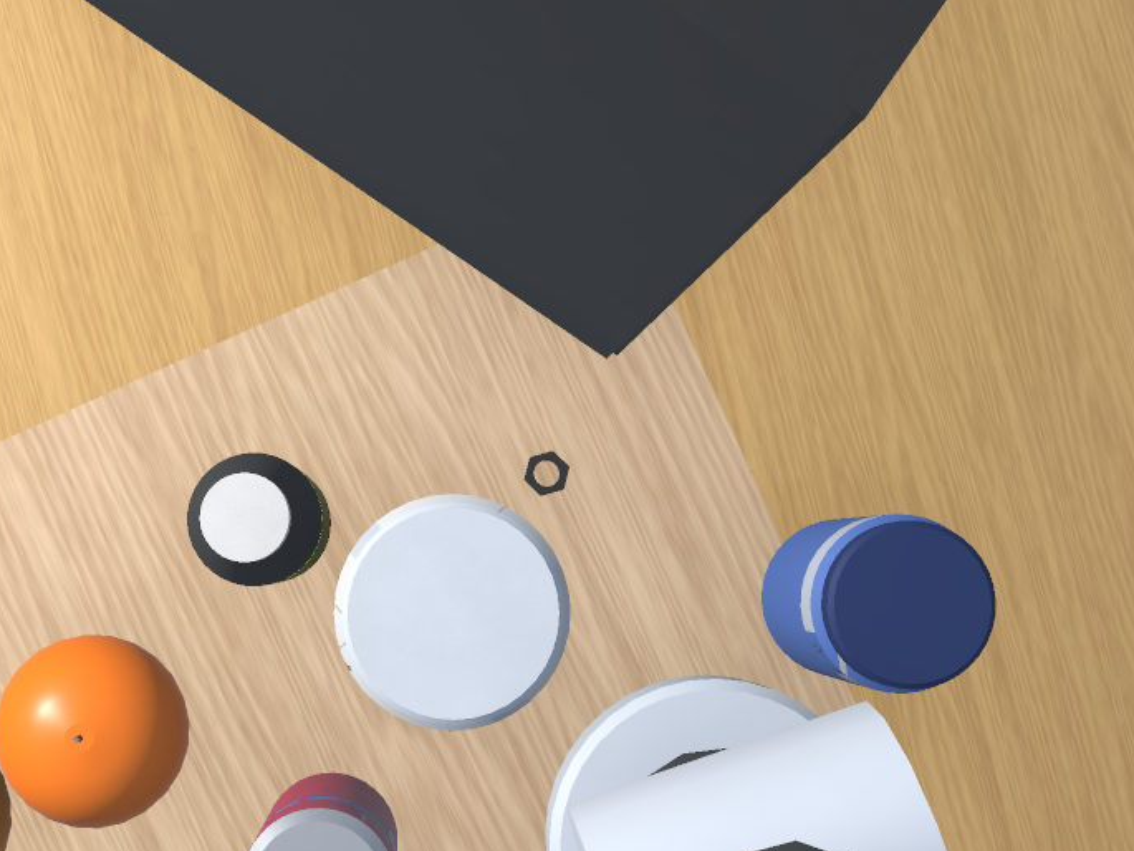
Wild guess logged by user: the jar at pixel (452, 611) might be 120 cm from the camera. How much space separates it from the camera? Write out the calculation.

True span: about 8.4 cm
Opposite edges: (335, 611), (570, 611)
Apparent span = 570 - 335 = 235 px
Focal length: about 2250 px
Depth = focal length * true span / apparent span = 2250 * 8.4 / 235 = 80.4 cm
